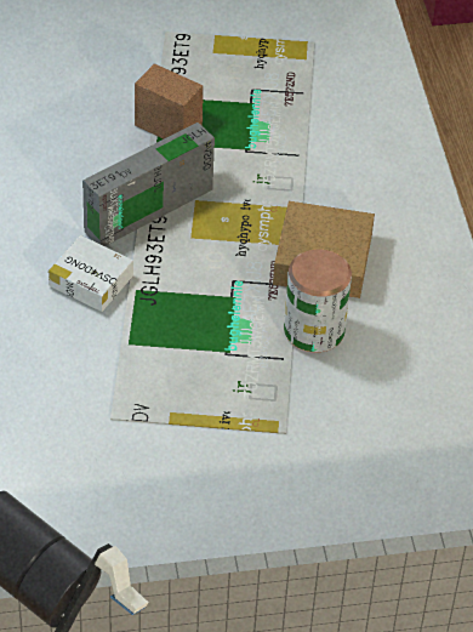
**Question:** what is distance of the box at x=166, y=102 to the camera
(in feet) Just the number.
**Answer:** 8.8

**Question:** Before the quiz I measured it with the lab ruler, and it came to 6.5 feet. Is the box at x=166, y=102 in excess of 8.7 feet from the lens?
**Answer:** no

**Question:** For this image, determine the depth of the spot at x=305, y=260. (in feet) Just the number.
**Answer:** 5.9

